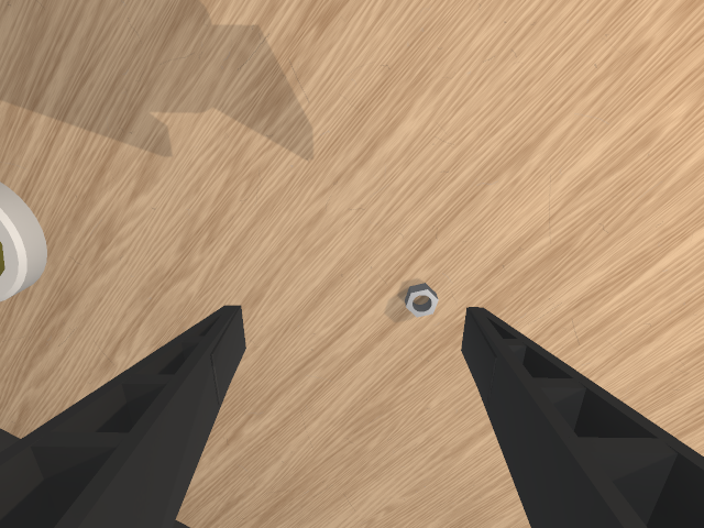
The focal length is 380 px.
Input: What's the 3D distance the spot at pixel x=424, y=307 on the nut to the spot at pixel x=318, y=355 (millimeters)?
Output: 88 mm
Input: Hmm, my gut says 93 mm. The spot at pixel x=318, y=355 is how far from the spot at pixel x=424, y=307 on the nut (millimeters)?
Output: 88 mm
